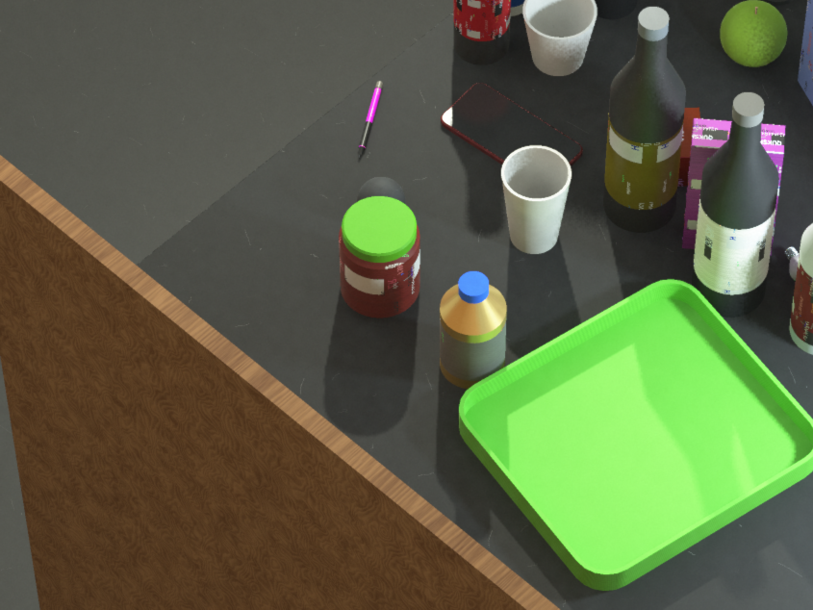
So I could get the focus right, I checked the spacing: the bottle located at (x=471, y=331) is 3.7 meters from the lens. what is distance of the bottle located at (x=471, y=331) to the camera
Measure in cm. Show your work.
Depth = 370.0 cm (given)
There's nothing to calculate: the depth is 370.0 cm.
